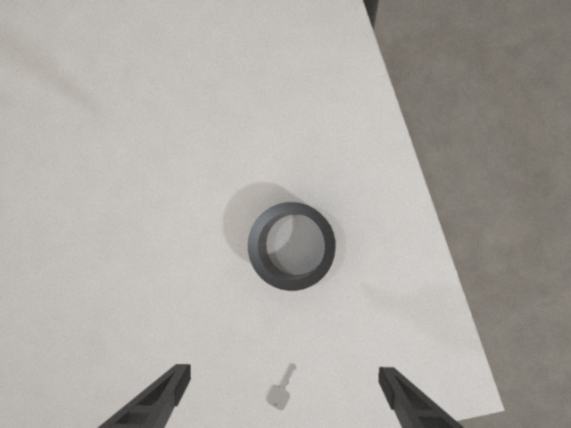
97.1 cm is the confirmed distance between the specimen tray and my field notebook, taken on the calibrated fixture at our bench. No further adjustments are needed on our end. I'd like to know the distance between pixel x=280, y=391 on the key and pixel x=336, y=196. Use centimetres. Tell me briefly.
approx 25.1 cm

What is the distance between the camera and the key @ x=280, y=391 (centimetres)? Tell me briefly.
Approximately 42.2 cm.

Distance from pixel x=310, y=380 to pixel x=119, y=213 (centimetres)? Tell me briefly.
~33.4 cm

